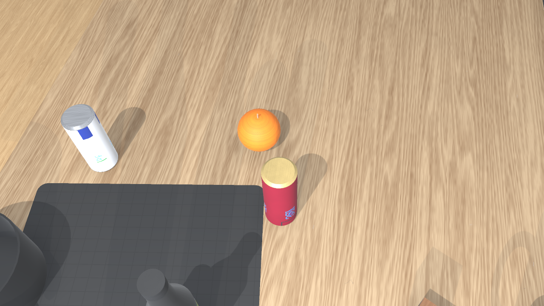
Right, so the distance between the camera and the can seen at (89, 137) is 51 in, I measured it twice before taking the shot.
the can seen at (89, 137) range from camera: 51 in
